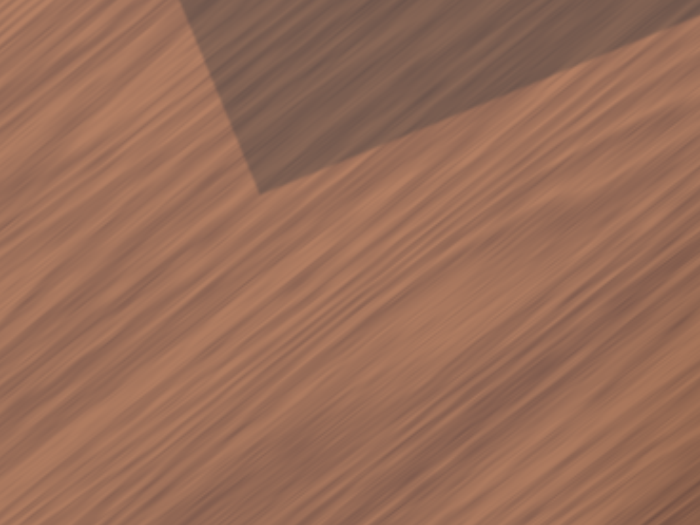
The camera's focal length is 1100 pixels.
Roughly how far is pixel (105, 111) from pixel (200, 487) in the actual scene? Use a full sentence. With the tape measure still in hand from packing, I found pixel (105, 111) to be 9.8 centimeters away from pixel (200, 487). Measured in 3D, the distance from pixel (105, 111) to pixel (200, 487) is 9.8 centimeters.
